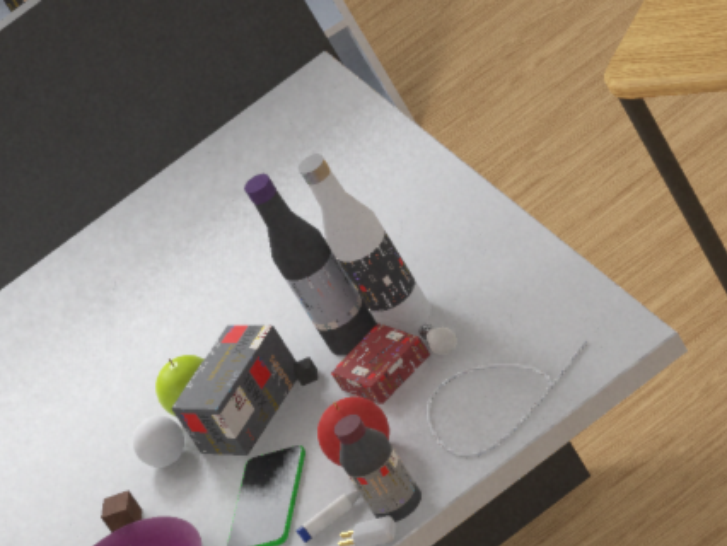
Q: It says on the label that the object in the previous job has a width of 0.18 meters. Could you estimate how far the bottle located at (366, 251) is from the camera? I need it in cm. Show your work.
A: Actual size ≈ 5.8 cm
Endpoints: (337, 258), (383, 229)
Apparent size = √((383 - 337)² + (258 - 229)²) = 54 px
Focal length ≈ 3980 px
Depth = focal length × actual size / apparent size = 3980 × 5.8 / 54 = 427.5 cm
